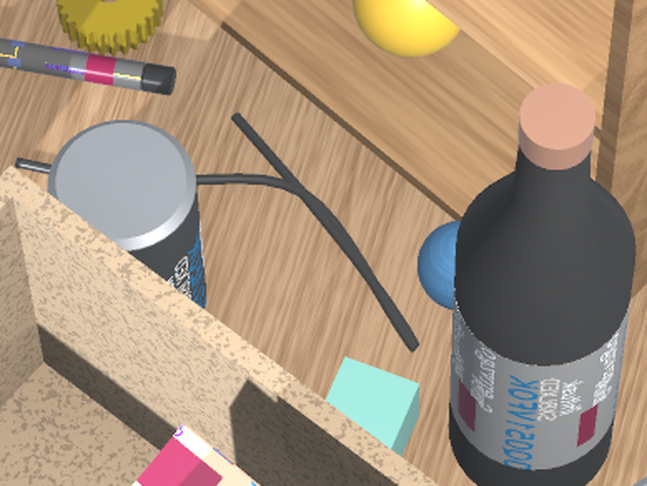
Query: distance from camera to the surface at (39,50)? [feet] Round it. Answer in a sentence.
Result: The range from the camera to the surface at (39,50) is 6 ft.
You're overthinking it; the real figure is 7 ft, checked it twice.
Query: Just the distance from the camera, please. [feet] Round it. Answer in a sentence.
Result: The camera is separated from the surface at (39,50) by 7 ft.
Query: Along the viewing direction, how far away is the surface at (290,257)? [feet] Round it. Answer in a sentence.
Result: The scene depth at the surface at (290,257) is 7 ft.
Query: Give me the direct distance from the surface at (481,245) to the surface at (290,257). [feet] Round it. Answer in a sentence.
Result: The distance from the surface at (481,245) to the surface at (290,257) is 1 ft.
